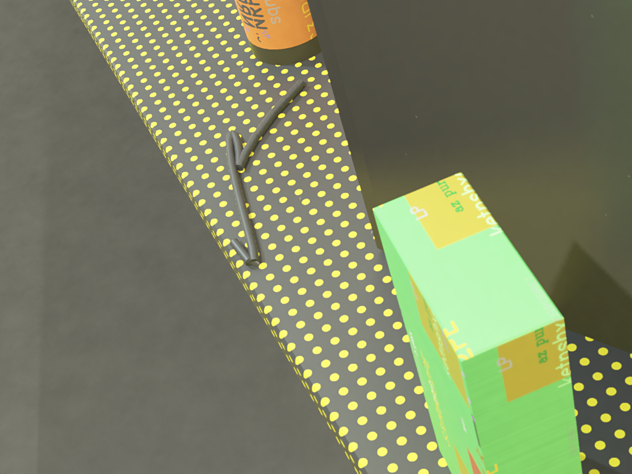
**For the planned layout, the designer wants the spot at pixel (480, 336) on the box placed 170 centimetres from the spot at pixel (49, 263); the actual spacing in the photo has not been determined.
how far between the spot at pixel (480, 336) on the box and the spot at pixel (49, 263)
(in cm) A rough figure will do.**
The distance is about 171 centimetres.

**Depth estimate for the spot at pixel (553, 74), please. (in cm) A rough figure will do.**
I'd say 47 centimetres.

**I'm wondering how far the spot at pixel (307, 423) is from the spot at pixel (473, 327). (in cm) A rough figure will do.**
126 centimetres

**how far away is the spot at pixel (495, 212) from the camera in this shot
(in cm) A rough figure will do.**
Maybe 56 centimetres.

